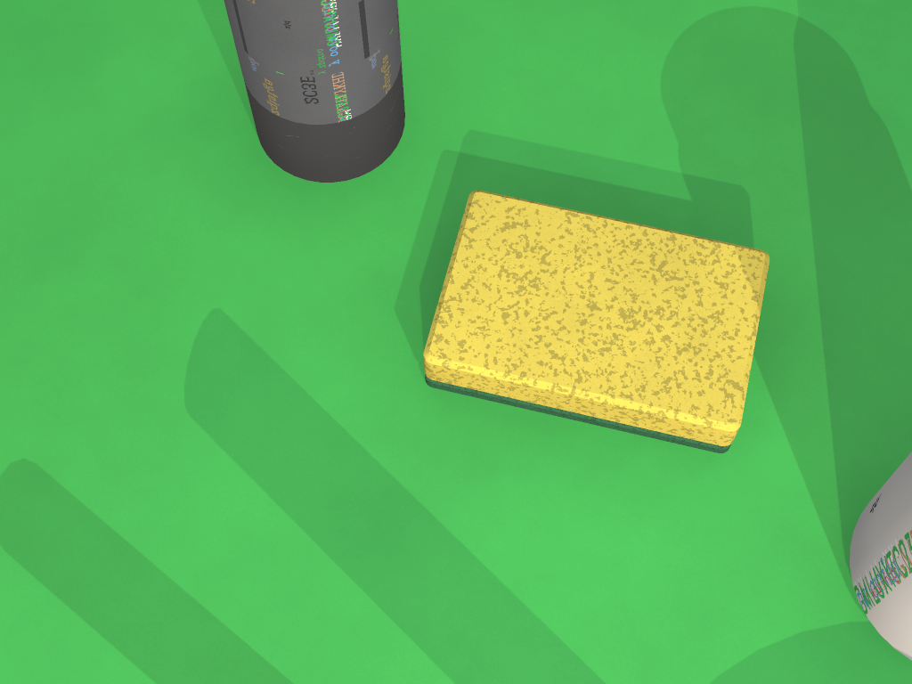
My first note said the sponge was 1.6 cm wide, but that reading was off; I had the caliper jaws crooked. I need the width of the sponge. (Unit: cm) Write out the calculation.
Distance ~ 49.1 cm
Edges: (575, 419), (619, 220)
Span in pixels = sqrt((619 - 575)**2 + (419 - 220)**2) = 204 px
Focal length ~ 1360 px
Physical span = distance * span in pixels / focal length = 49.1 * 204 / 1360 = 7.4 cm
